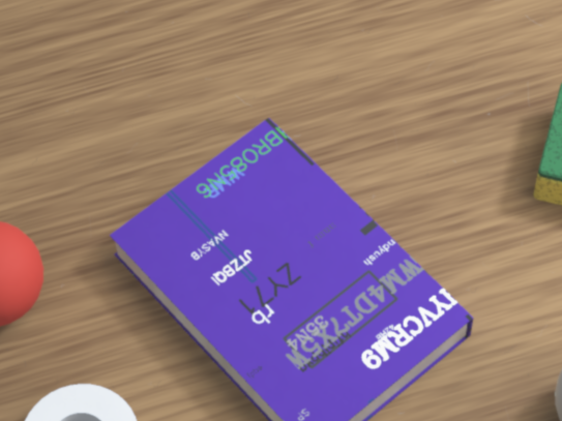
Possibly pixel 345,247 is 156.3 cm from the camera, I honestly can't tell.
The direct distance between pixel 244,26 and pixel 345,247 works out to 19.1 cm.
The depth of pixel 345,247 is 105.3 cm.
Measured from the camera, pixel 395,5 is 116.9 cm away.
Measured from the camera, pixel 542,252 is 107.8 cm away.
